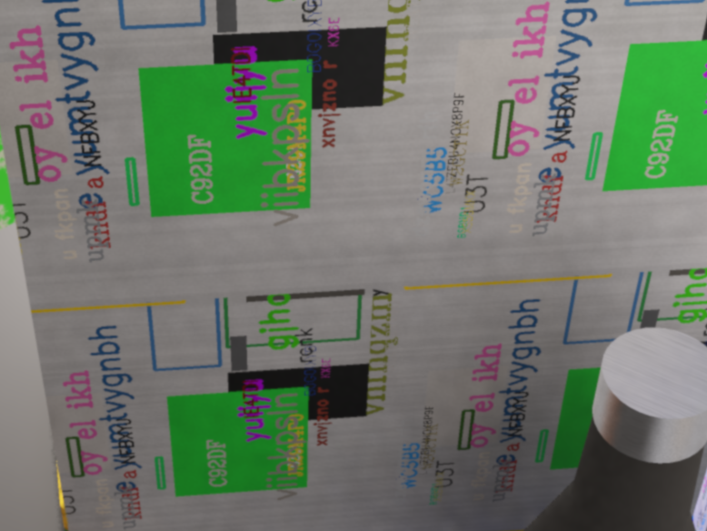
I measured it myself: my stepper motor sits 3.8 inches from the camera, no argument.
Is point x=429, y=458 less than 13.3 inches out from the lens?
no
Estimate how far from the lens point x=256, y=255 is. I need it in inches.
Its depth is about 17 inches.
